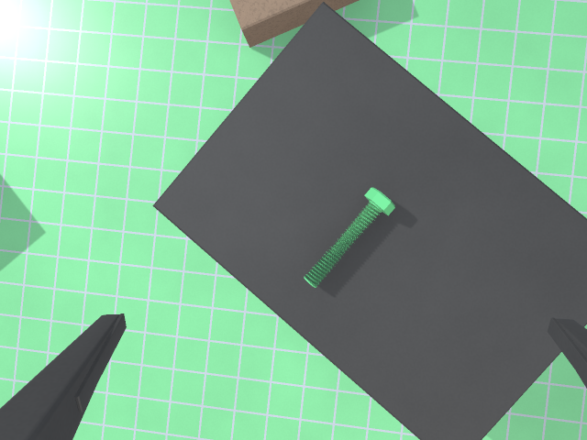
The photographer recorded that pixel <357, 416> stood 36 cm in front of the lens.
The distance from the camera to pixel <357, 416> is 36 cm.
